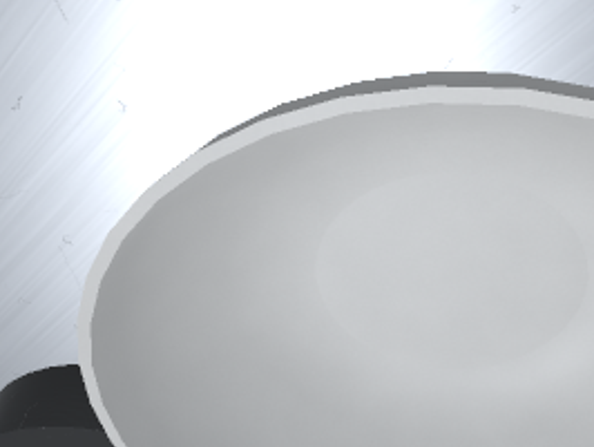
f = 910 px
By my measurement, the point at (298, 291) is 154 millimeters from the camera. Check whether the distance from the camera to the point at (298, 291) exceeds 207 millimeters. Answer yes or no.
no
